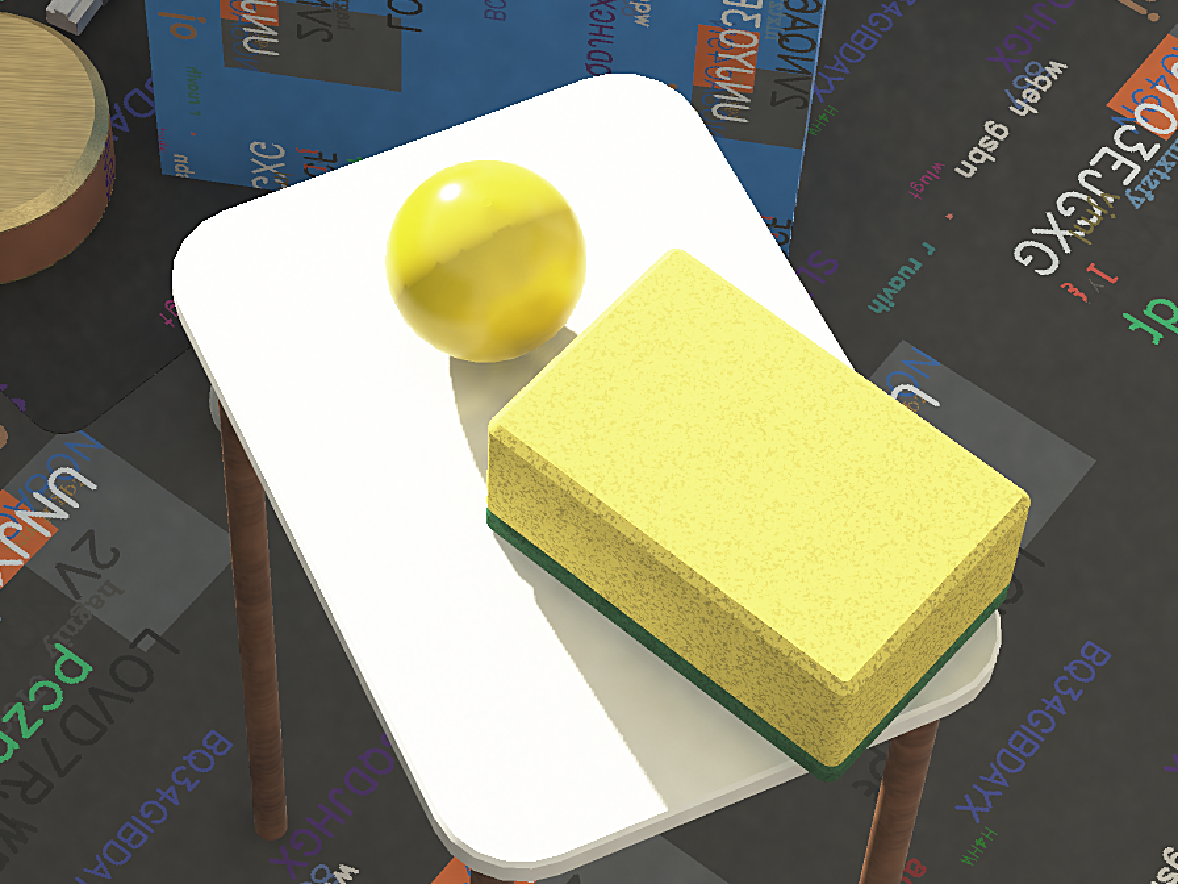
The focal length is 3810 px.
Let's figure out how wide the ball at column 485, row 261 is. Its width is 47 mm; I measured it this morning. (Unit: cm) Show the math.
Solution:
Physical size ≈ 4.7 cm (given)
No estimate is needed, so the answer is 4.7 cm.
